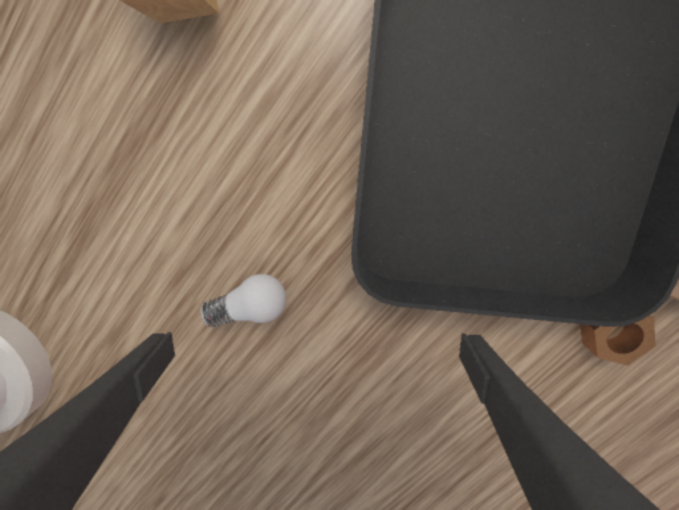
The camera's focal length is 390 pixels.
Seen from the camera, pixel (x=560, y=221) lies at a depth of 22 cm.
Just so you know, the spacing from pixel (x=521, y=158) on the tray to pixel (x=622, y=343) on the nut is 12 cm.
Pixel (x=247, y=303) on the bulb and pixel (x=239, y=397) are 8 cm apart.
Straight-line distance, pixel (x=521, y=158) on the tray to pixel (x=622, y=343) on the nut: 12 cm.
